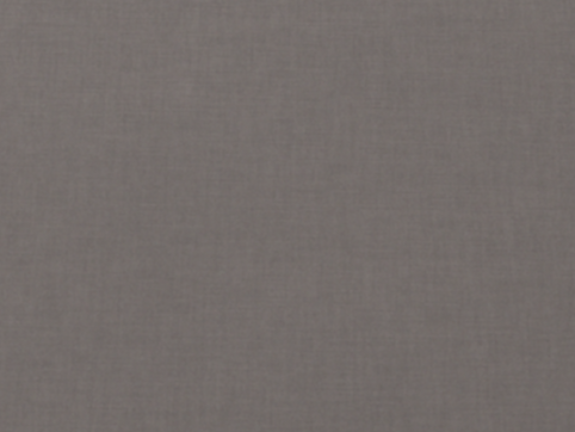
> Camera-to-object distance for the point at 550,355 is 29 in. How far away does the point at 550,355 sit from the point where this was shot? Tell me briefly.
Measured from the camera, the point at 550,355 is 29 in away.
